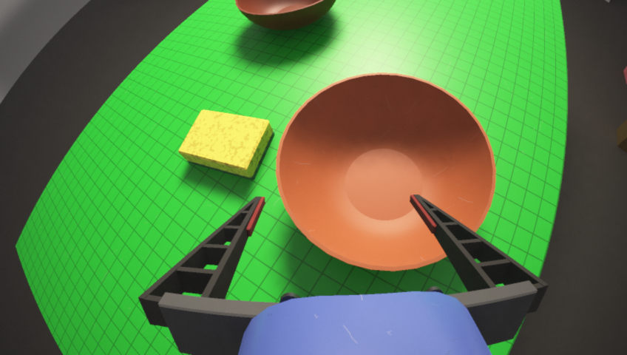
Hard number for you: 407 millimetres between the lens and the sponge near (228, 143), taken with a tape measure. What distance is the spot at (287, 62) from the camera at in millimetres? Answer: About 516 millimetres.
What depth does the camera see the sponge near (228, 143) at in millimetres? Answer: 407 millimetres.
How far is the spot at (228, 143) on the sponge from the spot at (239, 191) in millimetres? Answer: About 72 millimetres.
